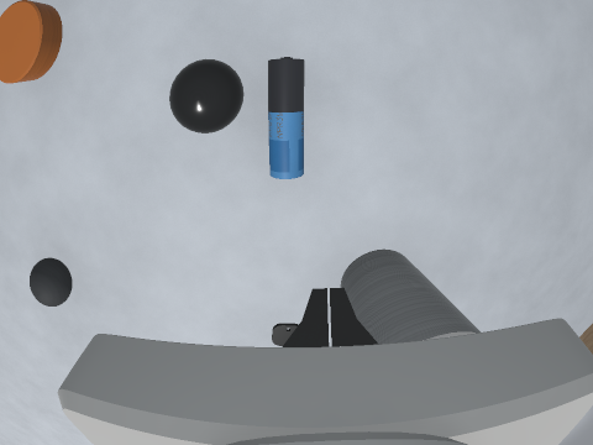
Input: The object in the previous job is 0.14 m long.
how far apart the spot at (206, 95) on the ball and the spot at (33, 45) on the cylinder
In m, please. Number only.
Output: 0.132
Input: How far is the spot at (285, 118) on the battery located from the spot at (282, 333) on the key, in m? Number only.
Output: 0.18
